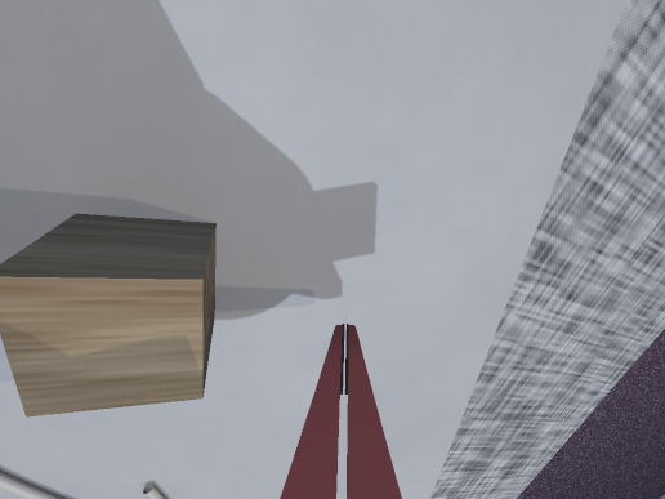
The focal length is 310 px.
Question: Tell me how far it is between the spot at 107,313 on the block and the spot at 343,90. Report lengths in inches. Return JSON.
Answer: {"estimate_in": 3.4}

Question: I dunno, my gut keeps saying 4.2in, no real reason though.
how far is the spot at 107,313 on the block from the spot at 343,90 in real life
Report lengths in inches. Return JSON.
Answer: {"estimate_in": 3.4}

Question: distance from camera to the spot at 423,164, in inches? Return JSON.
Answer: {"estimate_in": 4.5}

